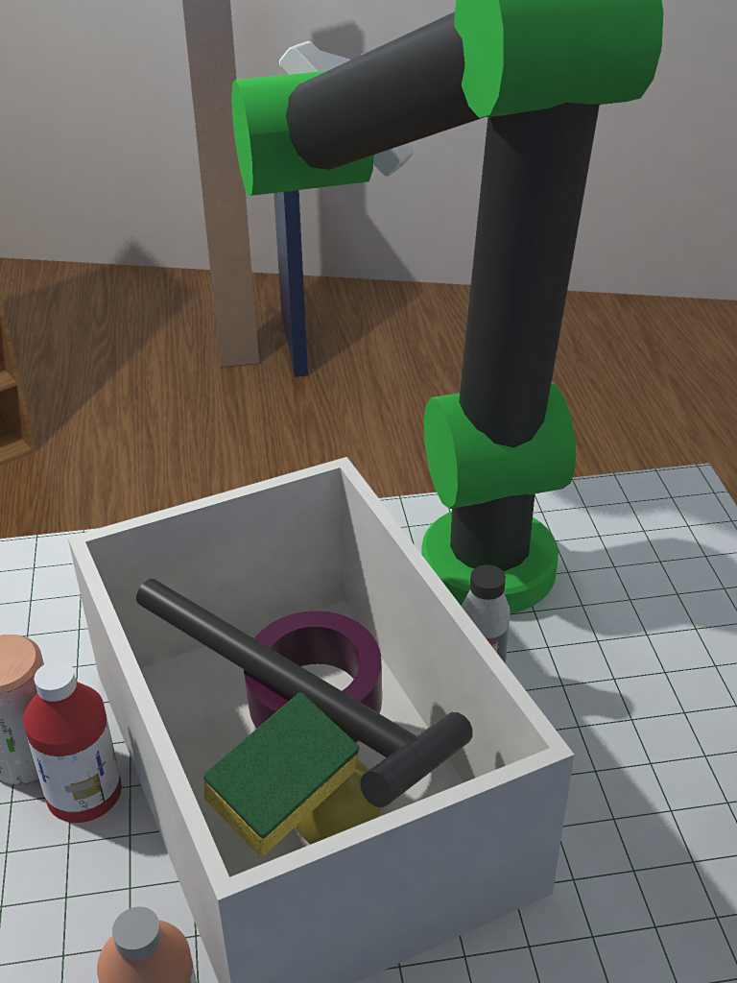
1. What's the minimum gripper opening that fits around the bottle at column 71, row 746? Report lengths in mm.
Roughly 61mm.
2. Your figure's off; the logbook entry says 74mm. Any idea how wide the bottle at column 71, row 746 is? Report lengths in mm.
74mm
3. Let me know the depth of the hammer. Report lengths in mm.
The camera is 1059mm from the hammer.
